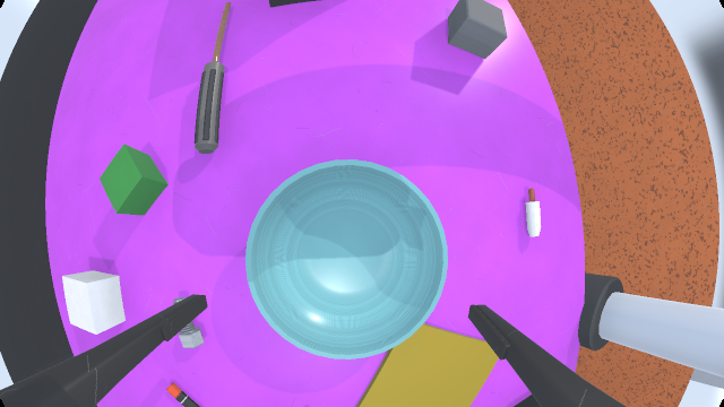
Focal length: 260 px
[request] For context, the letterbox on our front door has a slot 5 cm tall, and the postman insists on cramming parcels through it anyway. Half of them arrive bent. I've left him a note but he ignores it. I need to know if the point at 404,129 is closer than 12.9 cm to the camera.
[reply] no
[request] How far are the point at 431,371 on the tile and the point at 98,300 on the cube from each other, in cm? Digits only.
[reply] 24.4
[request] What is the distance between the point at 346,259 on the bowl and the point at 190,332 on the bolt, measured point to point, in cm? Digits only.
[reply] 11.6
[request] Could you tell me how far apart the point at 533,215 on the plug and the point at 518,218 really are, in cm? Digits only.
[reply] 1.3
